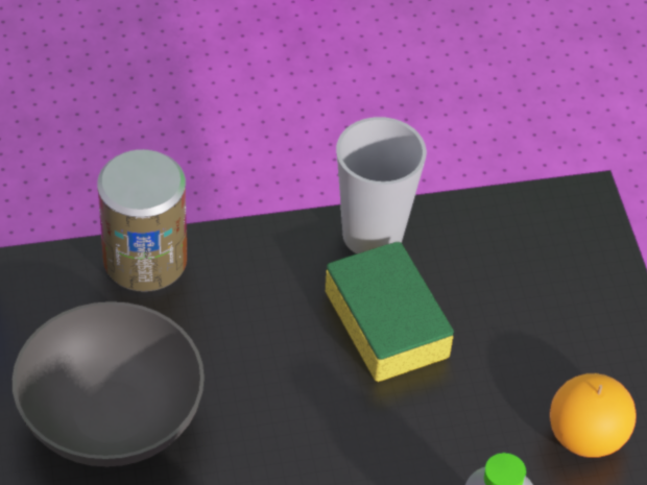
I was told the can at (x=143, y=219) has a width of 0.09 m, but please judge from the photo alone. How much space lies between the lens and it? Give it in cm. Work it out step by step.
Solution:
Actual span ≈ 7.1 cm
Opposite edges: (100, 221), (184, 219)
Span in the image = sqrt((184 - 100)^2 + (221 - 219)^2) = 84 px
Focal length ≈ 1950 px
Depth = focal length * actual span / span in the image = 1950 * 7.1 / 84 = 164.8 cm
